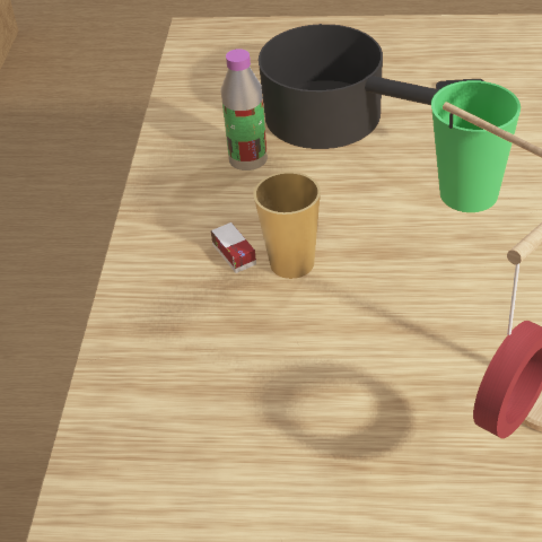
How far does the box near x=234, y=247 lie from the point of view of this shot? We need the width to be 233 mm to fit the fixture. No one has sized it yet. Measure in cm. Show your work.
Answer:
Actual size ≈ 3.4 cm
Endpoints: (223, 256), (244, 238)
Size in pixels = √((244 − 223)² + (256 − 238)²) = 28 px
Focal length ≈ 1070 px
Distance from the camera = focal length × actual size / size in pixels = 1070 × 3.4 / 28 = 129.9 cm
